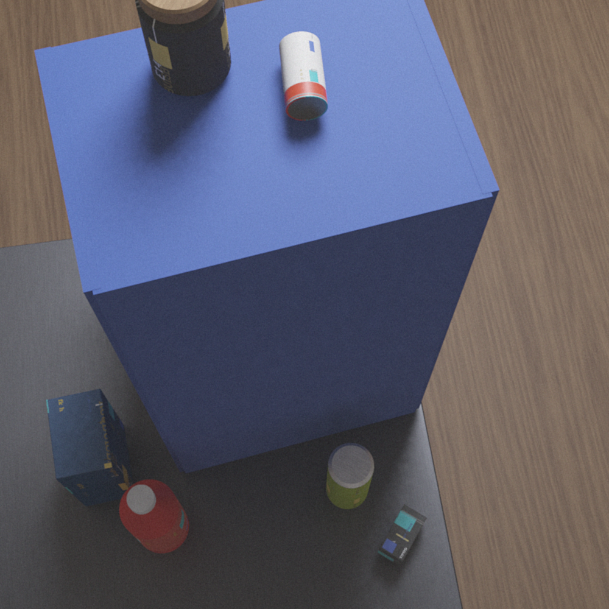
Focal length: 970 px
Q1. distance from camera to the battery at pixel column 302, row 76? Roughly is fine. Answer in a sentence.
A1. I'd say 0.75 meters.

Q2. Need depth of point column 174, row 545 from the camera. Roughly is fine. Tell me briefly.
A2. Depth: 1.19 meters.

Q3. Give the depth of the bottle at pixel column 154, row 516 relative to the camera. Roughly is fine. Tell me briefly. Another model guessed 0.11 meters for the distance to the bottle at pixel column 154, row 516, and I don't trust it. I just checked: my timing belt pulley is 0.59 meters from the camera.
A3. 1.08 meters from the camera.

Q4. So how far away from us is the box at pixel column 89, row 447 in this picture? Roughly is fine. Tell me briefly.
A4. Depth: 1.1 meters.

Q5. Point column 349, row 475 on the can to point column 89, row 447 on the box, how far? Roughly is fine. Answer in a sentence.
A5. The distance is about 0.3 meters.

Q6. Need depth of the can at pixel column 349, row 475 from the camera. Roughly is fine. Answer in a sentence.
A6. I'd say 1.11 meters.

